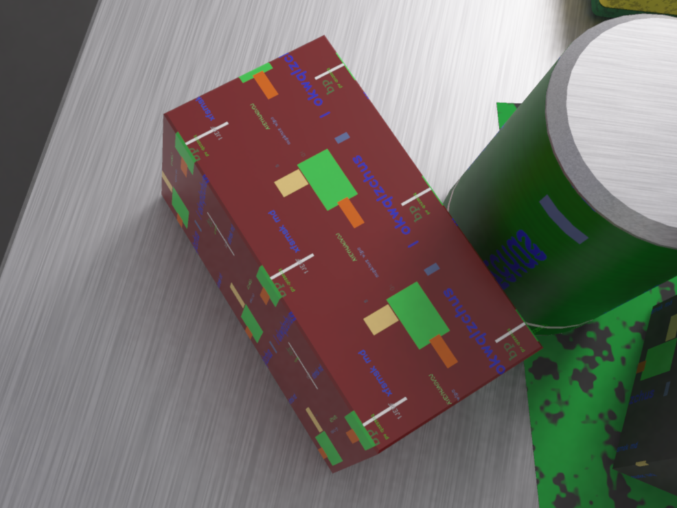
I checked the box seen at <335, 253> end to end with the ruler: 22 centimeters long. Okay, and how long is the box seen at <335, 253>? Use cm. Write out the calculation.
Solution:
Real span ~ 22.0 cm (your figure)
There's nothing to calculate: the length is 22.0 cm.
